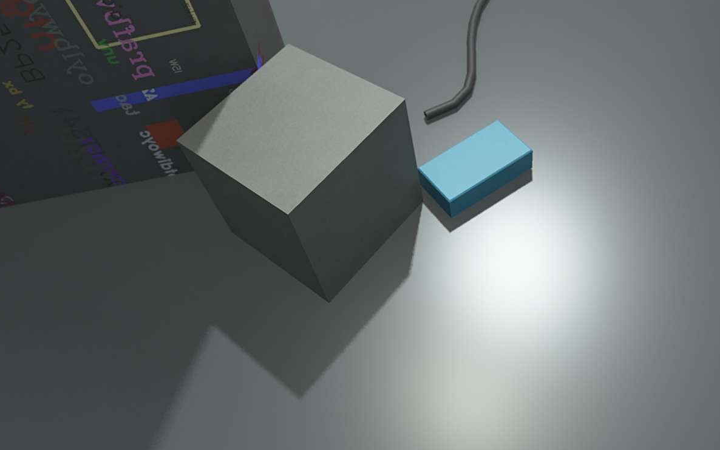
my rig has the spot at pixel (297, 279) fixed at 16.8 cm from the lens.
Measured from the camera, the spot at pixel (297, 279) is 16.8 cm away.
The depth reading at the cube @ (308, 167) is 13.9 cm.
